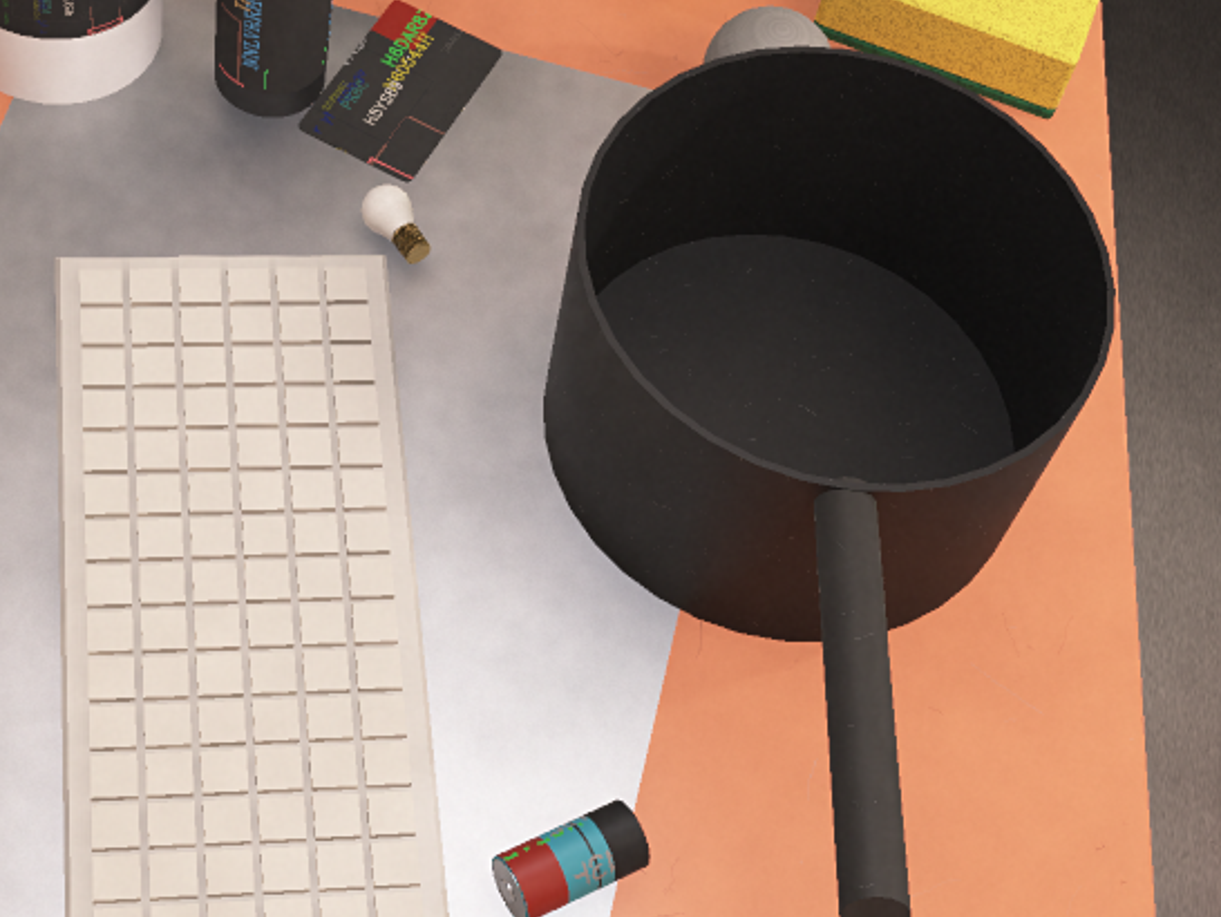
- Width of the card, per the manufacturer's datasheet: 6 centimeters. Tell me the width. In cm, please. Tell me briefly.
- 6 centimeters wide.
